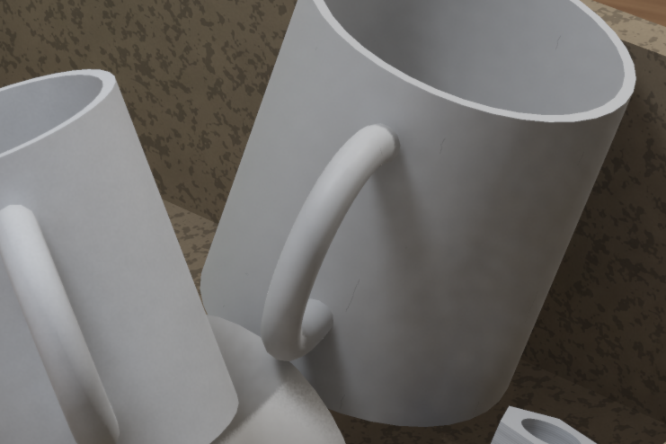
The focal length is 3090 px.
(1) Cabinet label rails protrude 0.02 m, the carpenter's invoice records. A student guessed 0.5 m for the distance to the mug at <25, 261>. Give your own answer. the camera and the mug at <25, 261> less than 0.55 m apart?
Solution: no
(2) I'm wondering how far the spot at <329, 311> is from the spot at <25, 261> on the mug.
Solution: 0.14 m
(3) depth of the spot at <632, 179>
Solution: 0.83 m
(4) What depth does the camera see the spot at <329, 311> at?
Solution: 0.77 m
